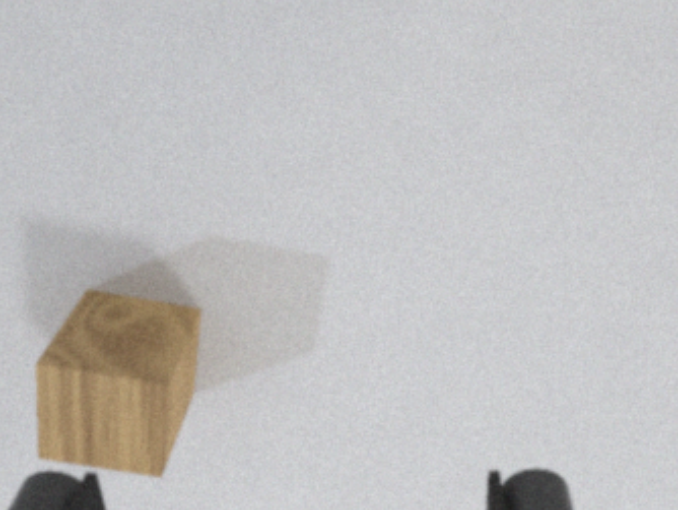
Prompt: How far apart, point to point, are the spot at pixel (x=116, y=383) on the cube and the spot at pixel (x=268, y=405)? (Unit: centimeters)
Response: Roughly 6 centimetres

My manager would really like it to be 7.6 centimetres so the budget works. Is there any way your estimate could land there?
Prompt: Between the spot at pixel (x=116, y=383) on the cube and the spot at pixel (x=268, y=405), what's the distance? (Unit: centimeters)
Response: Roughly 6 centimetres

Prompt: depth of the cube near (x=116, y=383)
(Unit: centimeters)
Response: Roughly 21.5 centimetres

